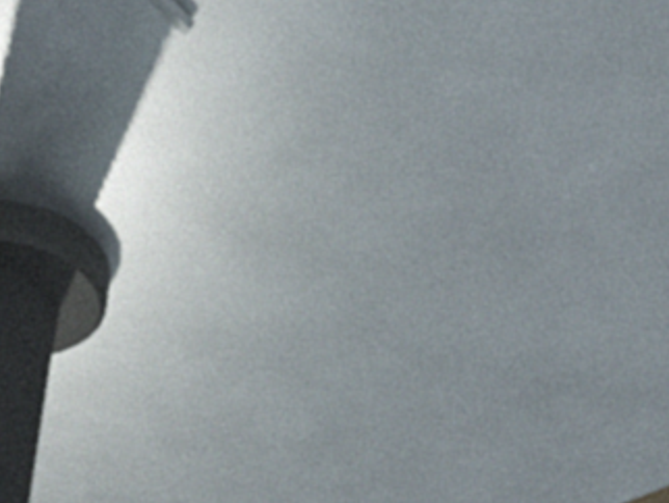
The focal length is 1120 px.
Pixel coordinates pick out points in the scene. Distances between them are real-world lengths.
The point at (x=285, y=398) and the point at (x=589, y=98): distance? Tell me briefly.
approx 0.235 m
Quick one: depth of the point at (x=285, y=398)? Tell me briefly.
The camera is 0.583 m from the point at (x=285, y=398).
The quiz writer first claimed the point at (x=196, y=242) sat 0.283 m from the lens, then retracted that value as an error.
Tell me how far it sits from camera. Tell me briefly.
Around 0.489 m.
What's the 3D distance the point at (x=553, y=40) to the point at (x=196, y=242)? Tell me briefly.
Looks like 0.177 m.
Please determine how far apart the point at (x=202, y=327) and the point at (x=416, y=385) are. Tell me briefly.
Estimated: 0.118 m.
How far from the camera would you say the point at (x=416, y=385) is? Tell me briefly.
I'd say 0.578 m.
